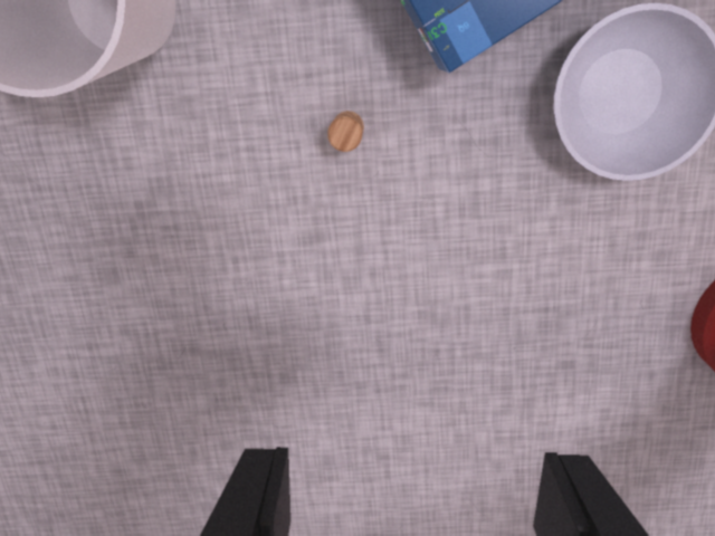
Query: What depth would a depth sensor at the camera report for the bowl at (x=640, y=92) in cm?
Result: 34.2
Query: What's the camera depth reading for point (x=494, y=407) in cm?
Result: 42.6
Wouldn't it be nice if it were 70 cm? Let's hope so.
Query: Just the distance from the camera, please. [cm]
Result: 42.6
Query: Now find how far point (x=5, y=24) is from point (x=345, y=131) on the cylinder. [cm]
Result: 17.4
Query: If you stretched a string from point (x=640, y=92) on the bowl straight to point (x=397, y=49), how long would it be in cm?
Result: 14.6
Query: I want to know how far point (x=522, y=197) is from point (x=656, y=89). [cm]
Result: 9.8
